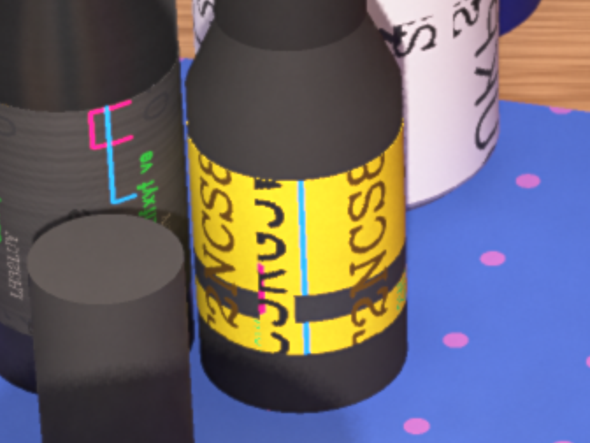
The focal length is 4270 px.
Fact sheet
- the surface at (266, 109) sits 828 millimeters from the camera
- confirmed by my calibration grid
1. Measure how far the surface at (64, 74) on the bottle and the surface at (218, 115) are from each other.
approx. 31 millimeters
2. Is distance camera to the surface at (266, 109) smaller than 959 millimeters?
yes
